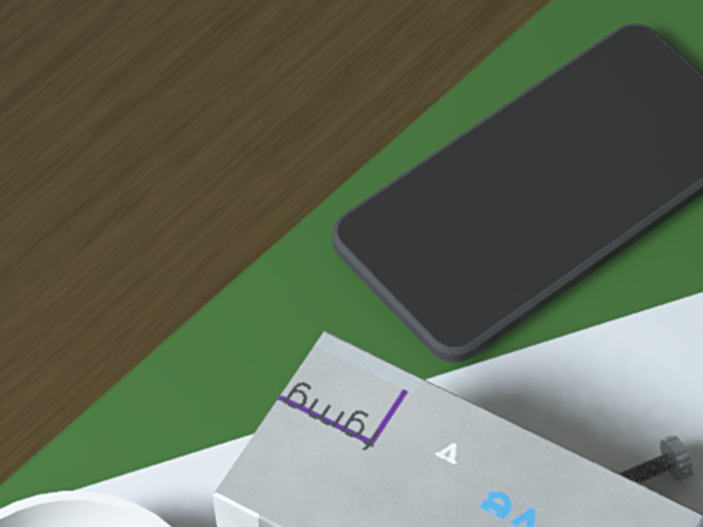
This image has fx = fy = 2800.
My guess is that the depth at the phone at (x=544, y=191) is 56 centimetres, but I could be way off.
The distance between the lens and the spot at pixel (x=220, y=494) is 81.3 centimetres.
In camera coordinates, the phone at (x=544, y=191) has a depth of 94.3 centimetres.
